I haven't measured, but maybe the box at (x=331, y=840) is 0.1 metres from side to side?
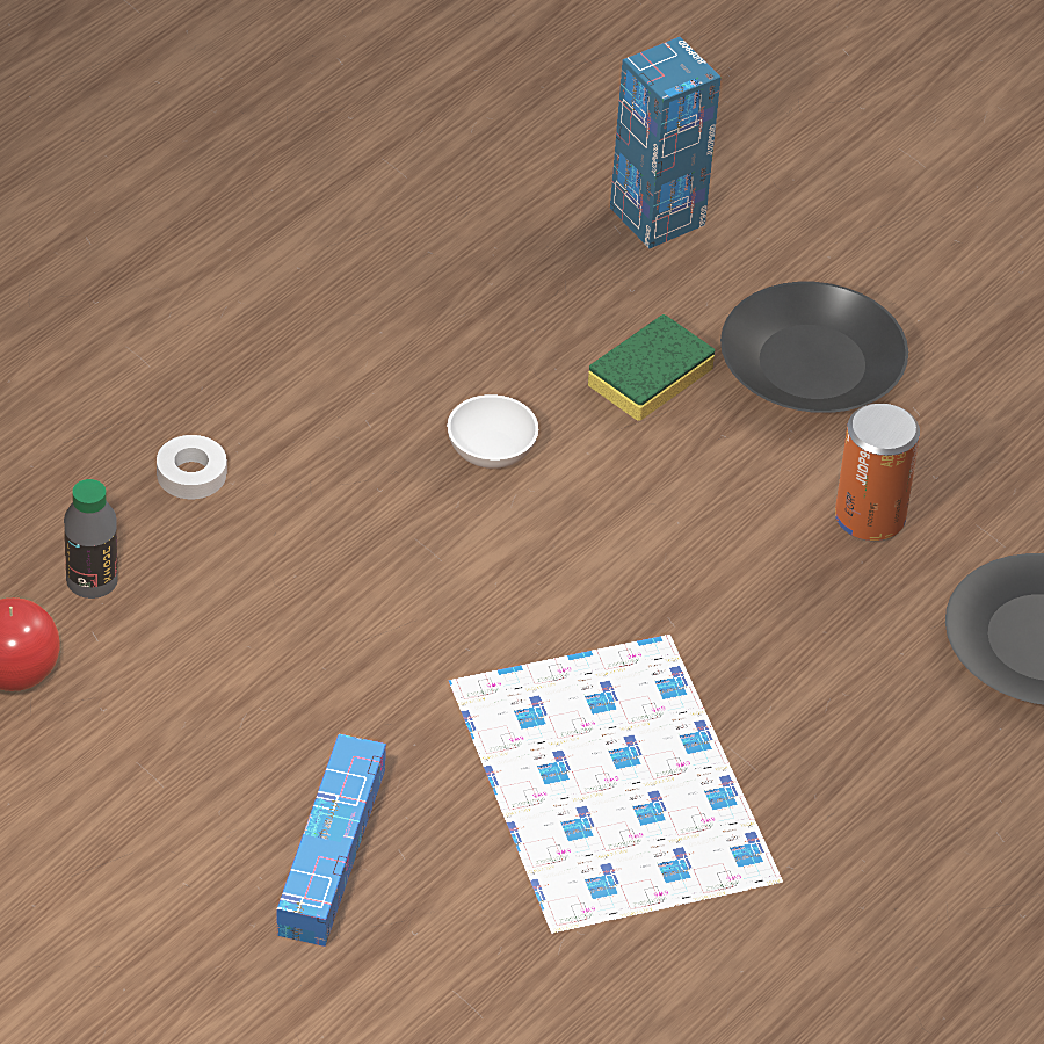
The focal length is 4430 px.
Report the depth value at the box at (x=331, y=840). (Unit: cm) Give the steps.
Actual size ≈ 4.8 cm
Edge pixels: (304, 830), (357, 848)
Size in the image = √((357 − 304)² + (848 − 830)²) = 56 px
Depth = focal length × actual size / size in the image = 4430 × 4.8 / 56 = 379.7 cm
